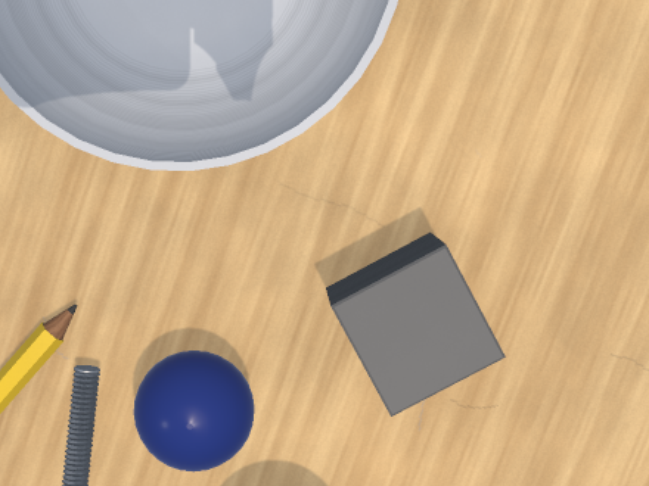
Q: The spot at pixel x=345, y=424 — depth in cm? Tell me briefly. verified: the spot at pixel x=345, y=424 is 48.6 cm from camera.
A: 48.6 cm from the camera.
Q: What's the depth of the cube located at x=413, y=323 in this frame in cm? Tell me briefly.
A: The camera is 43.4 cm from the cube located at x=413, y=323.
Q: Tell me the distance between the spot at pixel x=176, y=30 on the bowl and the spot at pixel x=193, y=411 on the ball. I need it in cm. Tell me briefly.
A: Straight line: 14.9 cm.
